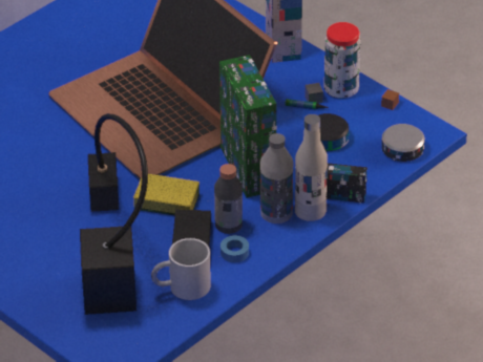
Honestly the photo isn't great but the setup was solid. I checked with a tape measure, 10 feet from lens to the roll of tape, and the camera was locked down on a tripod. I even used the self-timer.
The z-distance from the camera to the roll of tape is 10 feet.
